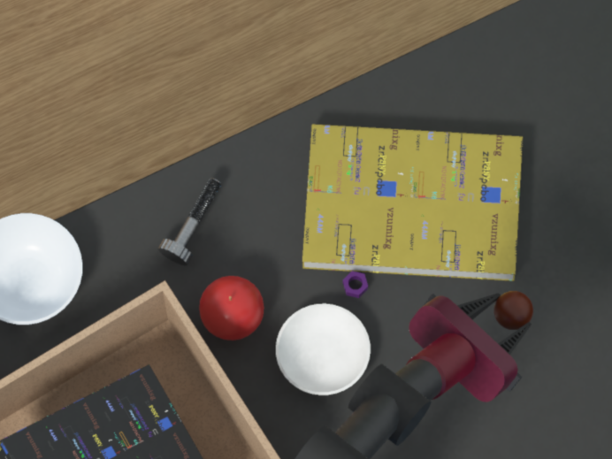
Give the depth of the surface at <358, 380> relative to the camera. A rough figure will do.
14 feet
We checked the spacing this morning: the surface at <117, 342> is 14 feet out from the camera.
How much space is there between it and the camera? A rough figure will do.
14 feet
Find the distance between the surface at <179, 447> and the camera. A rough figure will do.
14 feet
